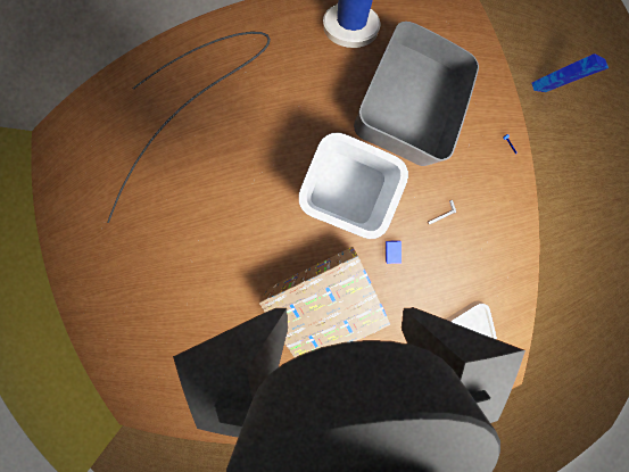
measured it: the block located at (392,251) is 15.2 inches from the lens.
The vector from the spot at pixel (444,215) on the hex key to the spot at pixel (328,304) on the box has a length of 9.1 inches.
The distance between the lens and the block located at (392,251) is 15.2 inches.
